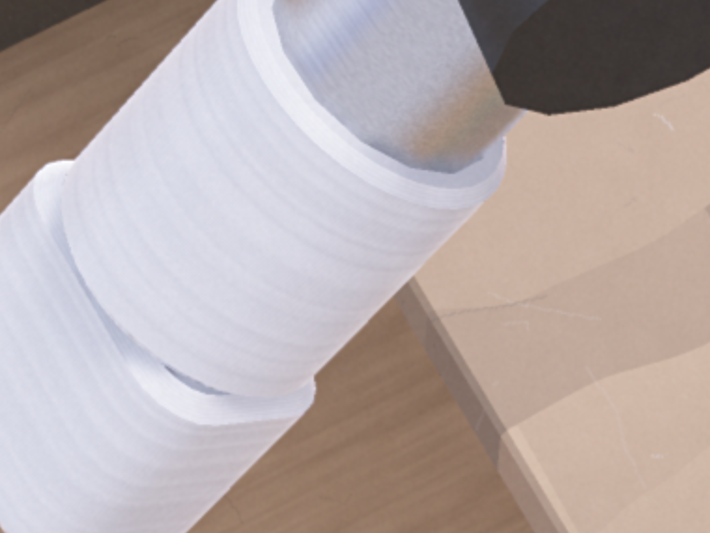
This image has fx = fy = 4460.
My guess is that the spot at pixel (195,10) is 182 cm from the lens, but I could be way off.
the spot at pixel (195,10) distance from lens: 196 cm
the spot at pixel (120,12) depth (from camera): 195 cm
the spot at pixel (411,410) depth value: 188 cm
